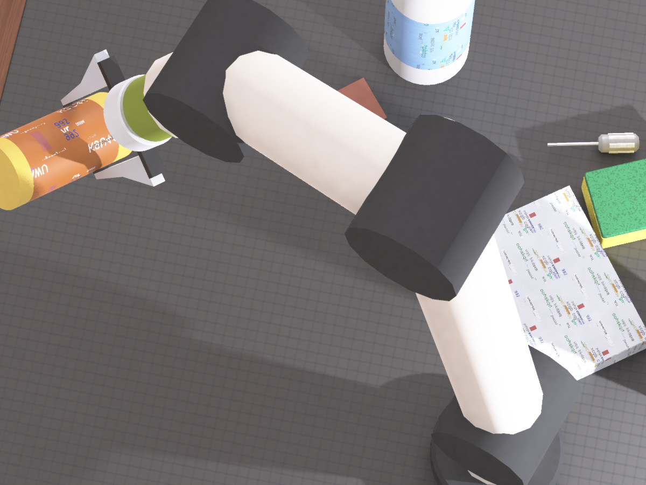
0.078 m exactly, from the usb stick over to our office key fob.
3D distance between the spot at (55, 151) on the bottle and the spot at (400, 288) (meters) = 0.4
